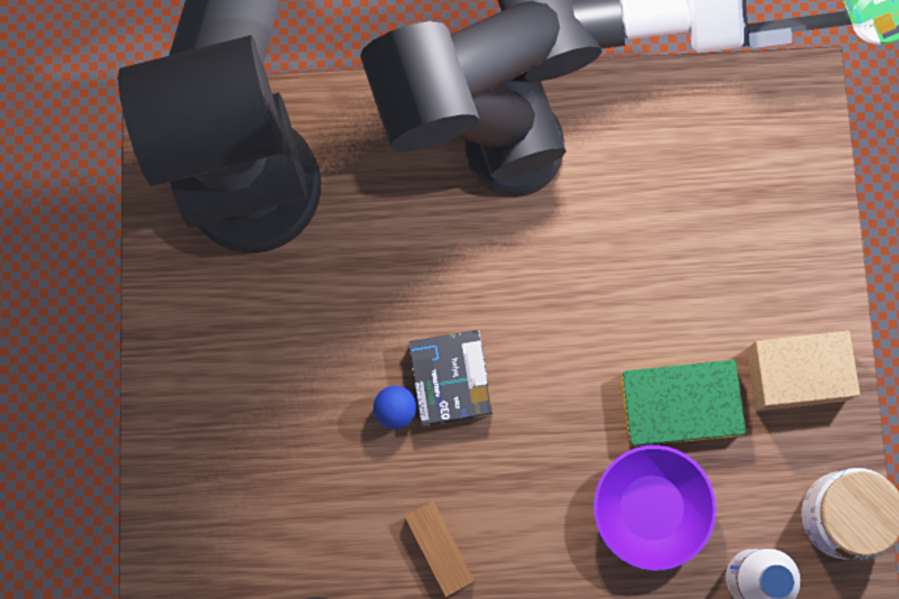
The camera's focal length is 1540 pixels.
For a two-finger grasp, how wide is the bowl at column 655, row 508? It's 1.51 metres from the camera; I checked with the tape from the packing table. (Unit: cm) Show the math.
Distance ≈ 151.0 cm (from the question)
Endpoints: (600, 480), (708, 534)
Span in pixels = √((708 − 600)² + (534 − 480)²) = 121 px
Real span = distance × span in pixels / focal length = 151.0 × 121 / 1540 = 11.9 cm
